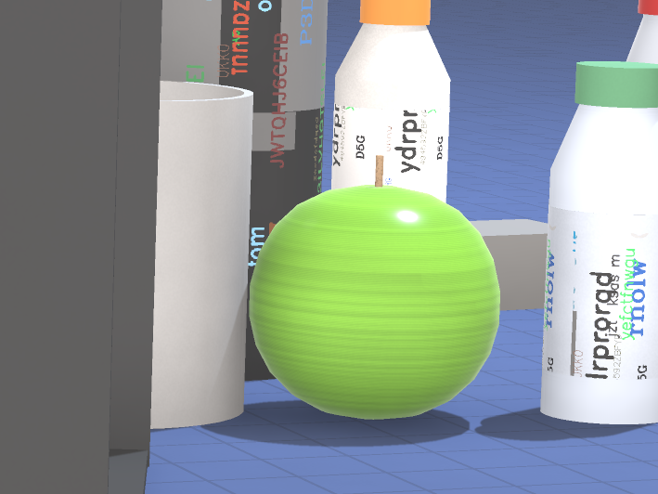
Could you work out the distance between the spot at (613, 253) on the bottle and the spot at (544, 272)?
about 278 mm
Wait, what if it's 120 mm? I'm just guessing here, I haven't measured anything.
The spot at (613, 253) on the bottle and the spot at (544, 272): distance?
about 278 mm
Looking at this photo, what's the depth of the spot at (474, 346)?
about 1214 mm
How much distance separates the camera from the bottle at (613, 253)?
about 1234 mm
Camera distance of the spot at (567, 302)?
about 1242 mm
